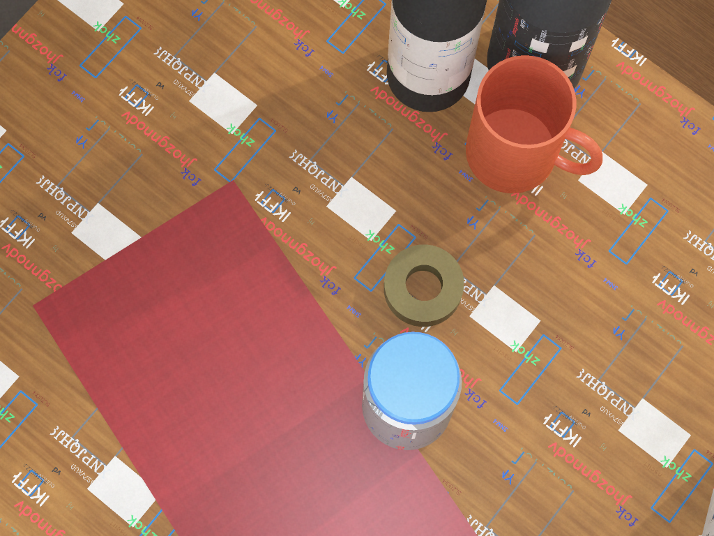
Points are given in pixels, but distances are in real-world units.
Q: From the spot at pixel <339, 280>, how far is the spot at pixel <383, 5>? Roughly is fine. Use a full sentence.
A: Measured in 3D, the distance from the spot at pixel <339, 280> to the spot at pixel <383, 5> is 0.26 meters.
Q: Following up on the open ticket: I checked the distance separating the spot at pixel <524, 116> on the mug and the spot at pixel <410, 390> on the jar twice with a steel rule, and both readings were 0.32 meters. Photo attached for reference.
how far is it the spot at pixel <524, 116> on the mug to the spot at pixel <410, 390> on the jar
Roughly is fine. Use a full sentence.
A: The straight-line distance between the spot at pixel <524, 116> on the mug and the spot at pixel <410, 390> on the jar is 0.32 meters.
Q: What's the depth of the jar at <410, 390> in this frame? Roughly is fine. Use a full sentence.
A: The camera sees the jar at <410, 390> at a depth of 1.12 meters.
